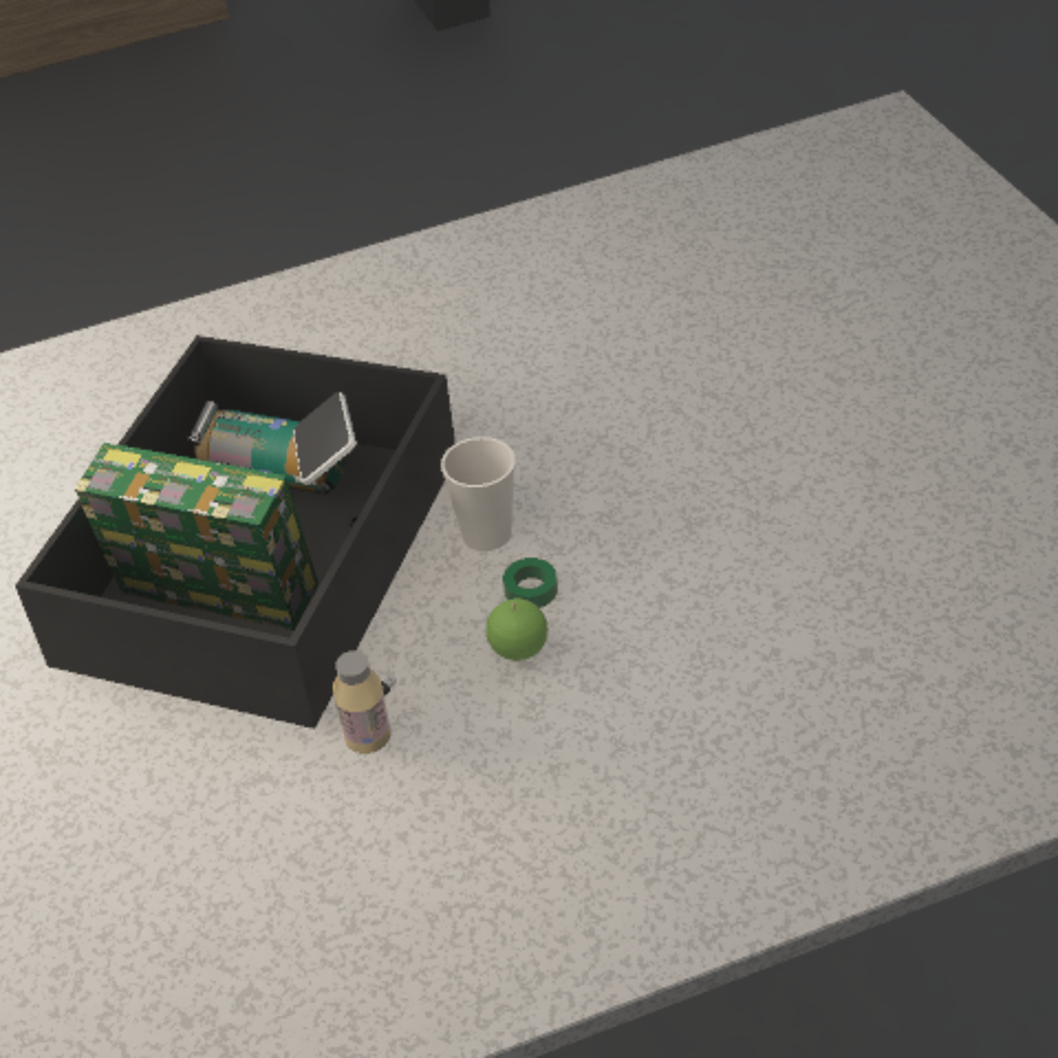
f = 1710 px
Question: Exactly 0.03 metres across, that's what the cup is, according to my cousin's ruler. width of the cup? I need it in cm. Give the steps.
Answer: True size: about 3.0 cm (your figure)
Answer: 3.0 cm
